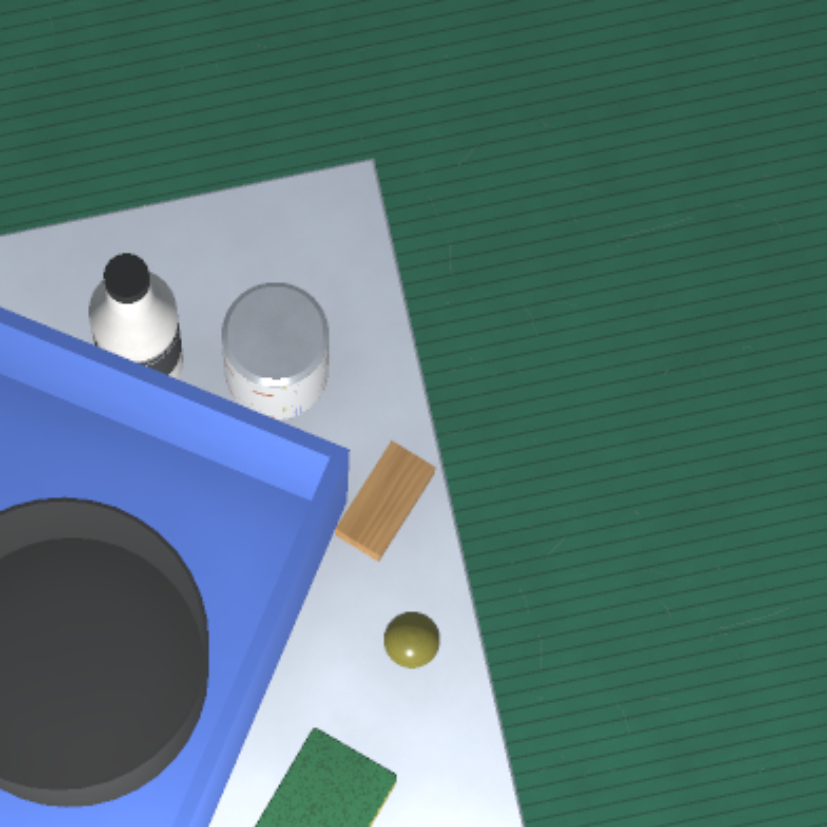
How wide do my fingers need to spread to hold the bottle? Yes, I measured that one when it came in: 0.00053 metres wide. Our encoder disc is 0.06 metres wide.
About 0.06 metres, going by the photo. Is 0.00053 metres a typo?

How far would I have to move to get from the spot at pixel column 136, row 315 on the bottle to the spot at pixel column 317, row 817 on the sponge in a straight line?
approx. 0.37 metres

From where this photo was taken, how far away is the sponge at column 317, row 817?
approx. 2.64 metres

